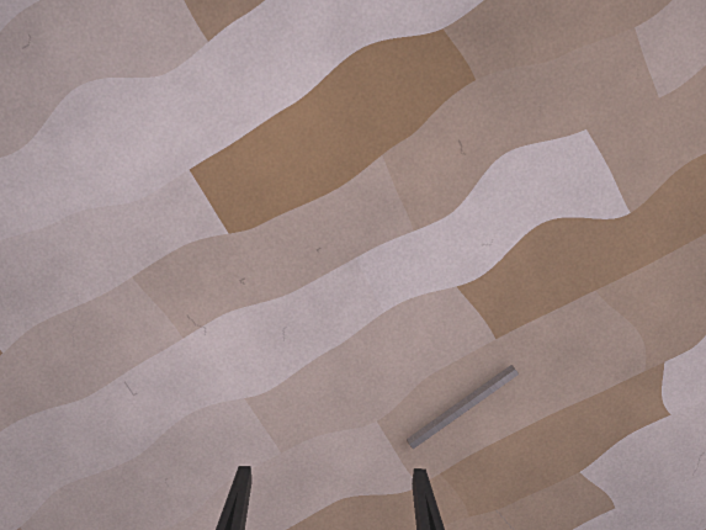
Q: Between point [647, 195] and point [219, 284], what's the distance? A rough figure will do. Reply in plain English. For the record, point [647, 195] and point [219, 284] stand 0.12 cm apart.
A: 0.12 cm can't be right. It looks like about 0.12 meters.
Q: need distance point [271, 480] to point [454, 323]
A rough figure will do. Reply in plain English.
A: My estimate is 0.07 meters.
